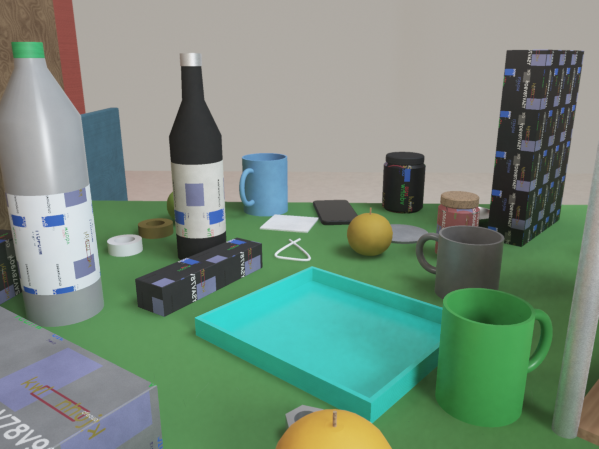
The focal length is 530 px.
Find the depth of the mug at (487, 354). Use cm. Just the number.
42.6

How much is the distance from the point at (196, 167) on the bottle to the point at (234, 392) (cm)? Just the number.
36.7

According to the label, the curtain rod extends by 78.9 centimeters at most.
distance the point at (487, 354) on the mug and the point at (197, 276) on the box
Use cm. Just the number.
37.3

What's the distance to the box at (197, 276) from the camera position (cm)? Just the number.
67.2

